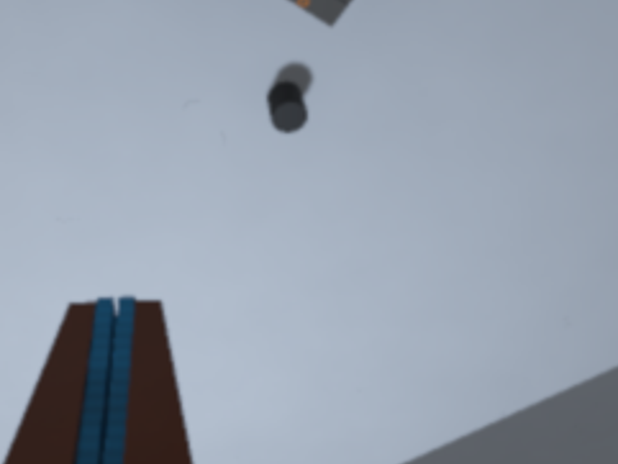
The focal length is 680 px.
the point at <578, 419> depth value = 1.81 m.
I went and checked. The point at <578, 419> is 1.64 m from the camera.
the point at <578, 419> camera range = 1.64 m.
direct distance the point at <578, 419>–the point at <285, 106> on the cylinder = 1.52 m.
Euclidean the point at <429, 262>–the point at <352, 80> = 0.14 m.
